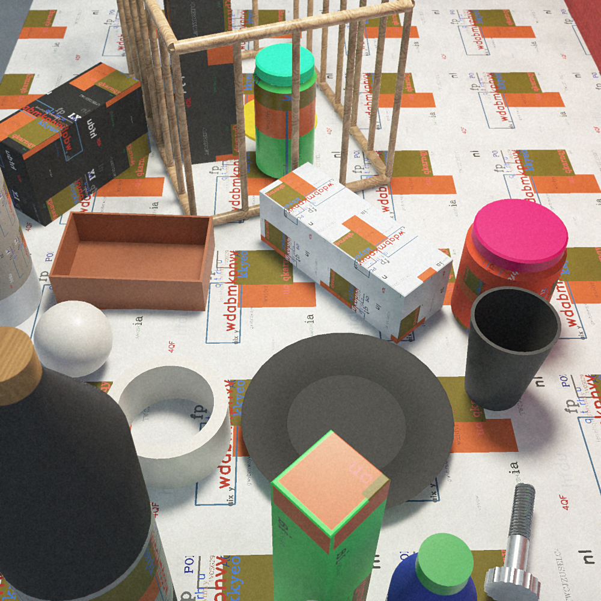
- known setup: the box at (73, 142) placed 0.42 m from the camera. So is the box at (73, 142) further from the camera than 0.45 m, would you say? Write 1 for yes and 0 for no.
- 0
